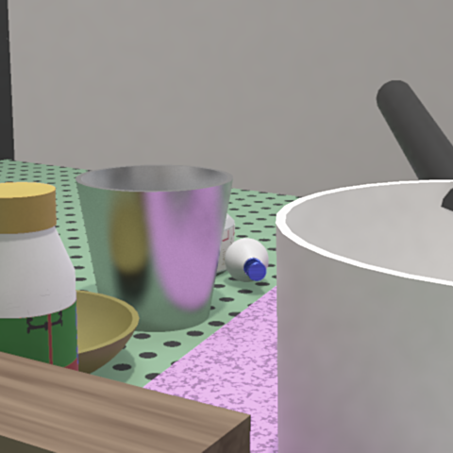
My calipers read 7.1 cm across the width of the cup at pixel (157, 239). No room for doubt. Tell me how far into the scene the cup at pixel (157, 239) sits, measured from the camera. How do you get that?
Physical size: about 7.1 cm (as stated)
Edges: (89, 248), (220, 248)
Size in pixels = 220 - 89 = 131 px
Focal length: about 930 px
Depth = focal length * physical size / size in pixels = 930 * 7.1 / 131 = 50.4 cm
